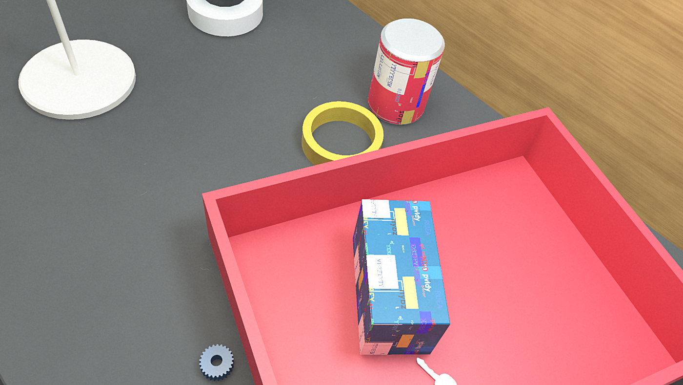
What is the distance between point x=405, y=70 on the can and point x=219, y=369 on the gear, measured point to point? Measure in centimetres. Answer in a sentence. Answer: My estimate is 36.9cm.
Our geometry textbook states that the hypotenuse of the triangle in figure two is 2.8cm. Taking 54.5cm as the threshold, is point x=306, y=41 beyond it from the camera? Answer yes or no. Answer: Yes
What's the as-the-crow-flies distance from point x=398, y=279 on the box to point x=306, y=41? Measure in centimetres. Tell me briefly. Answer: Estimated: 41.9cm.
